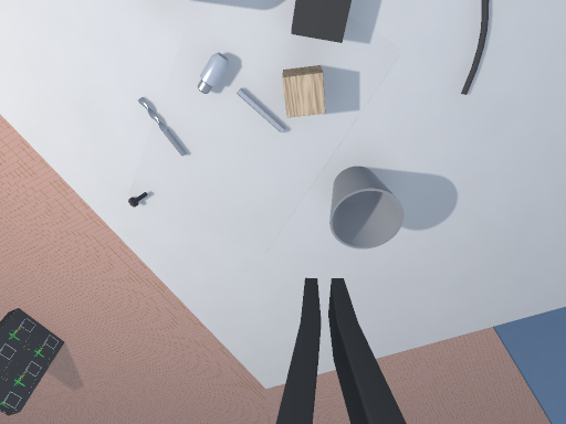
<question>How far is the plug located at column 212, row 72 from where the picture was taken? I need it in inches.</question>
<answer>Roughly 15 in</answer>
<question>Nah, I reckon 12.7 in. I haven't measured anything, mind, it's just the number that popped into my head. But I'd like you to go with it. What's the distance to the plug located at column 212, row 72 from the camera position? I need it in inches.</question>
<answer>Roughly 15 in</answer>
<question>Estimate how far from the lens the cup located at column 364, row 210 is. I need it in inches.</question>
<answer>Roughly 18.9 in</answer>
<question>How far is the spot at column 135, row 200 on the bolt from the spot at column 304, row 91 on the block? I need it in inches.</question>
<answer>Roughly 11.3 in</answer>
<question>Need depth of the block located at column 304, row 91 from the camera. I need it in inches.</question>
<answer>Roughly 14.6 in</answer>
